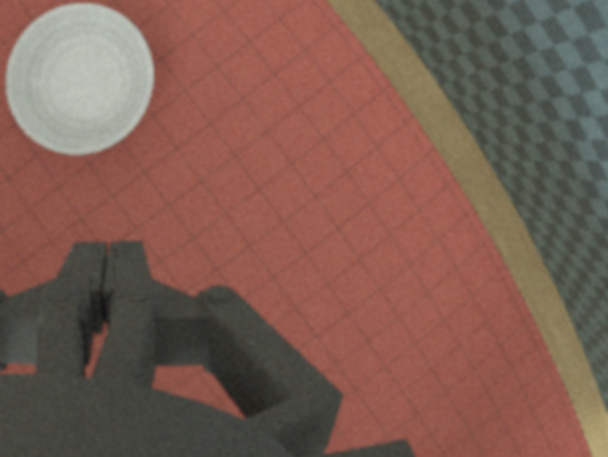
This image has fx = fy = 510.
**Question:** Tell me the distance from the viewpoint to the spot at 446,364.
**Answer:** About 35.5 cm.

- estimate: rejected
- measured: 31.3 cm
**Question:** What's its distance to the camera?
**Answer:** 31.3 cm.

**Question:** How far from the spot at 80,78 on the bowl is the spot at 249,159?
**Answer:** About 10.4 cm.

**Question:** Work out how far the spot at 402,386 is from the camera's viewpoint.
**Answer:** About 31 cm.

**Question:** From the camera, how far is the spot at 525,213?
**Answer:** About 96.2 cm.

